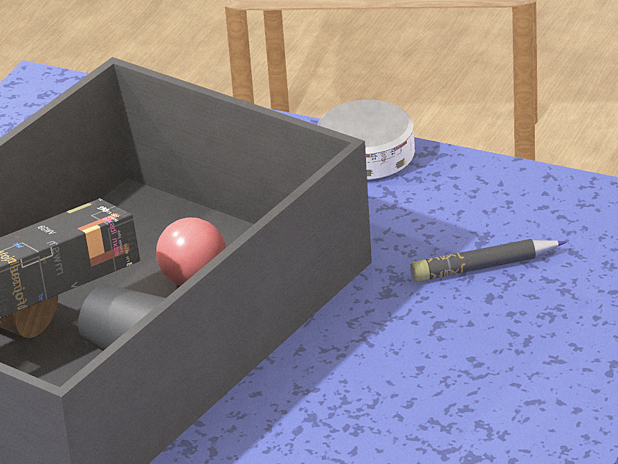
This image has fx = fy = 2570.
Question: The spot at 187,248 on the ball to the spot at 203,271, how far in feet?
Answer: About 0.5 feet.

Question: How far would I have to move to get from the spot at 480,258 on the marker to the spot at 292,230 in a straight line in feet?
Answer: About 0.6 feet.

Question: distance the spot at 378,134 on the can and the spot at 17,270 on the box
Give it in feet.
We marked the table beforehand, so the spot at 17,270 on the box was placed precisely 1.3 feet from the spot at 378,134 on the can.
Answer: 1.3 feet.

